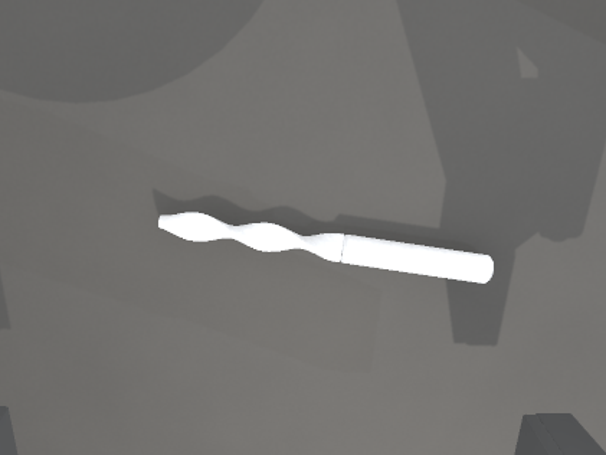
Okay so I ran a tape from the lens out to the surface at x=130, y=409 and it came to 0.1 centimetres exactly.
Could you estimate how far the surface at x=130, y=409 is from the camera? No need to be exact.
0.1 centimetres can't be right. It looks like about 14 centimetres.
